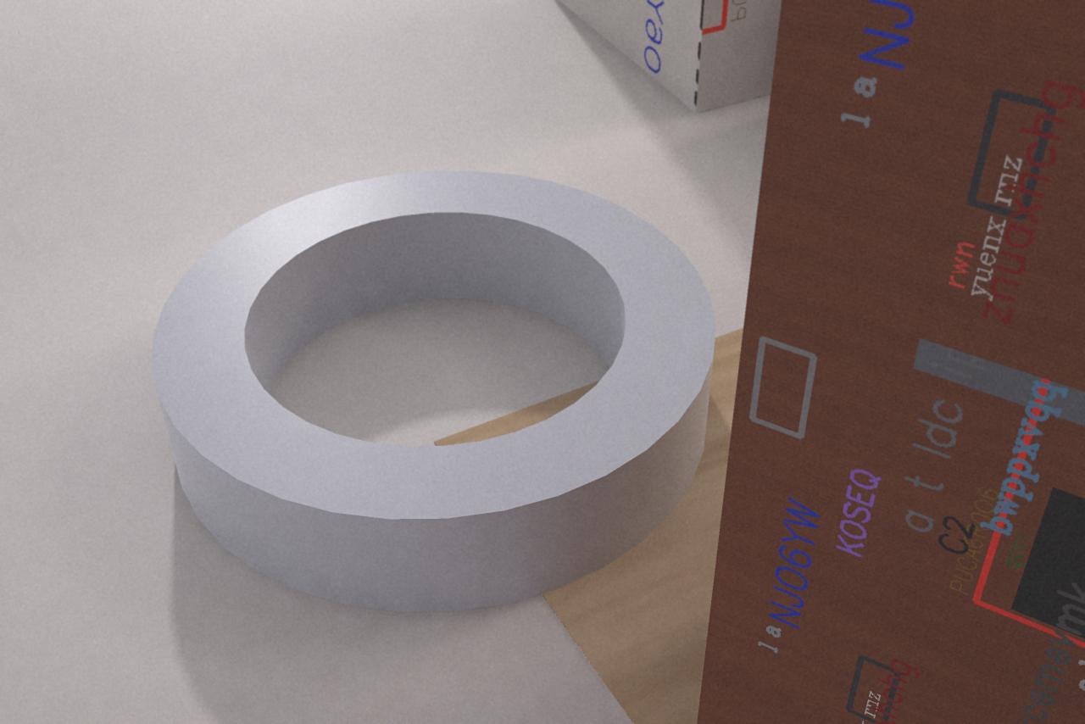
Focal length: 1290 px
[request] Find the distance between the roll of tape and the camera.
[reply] Maybe 22 centimeters.
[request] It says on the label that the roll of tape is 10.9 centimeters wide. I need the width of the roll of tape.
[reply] 10.9 centimeters
